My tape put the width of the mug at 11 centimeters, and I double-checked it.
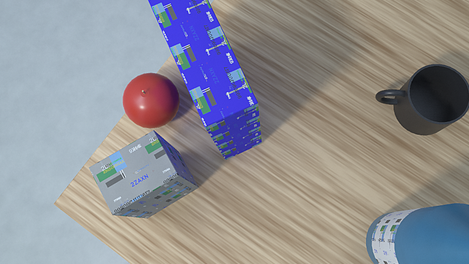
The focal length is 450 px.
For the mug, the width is 11 centimeters.
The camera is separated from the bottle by 40 centimeters.
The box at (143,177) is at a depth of 53 centimeters.
